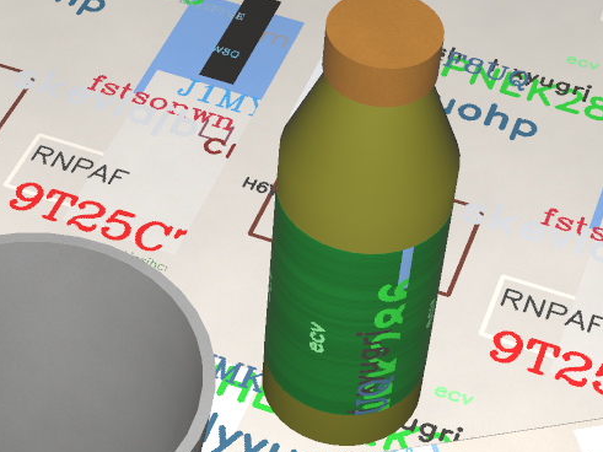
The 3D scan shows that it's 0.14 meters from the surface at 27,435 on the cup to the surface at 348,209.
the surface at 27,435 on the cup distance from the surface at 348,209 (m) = 0.14
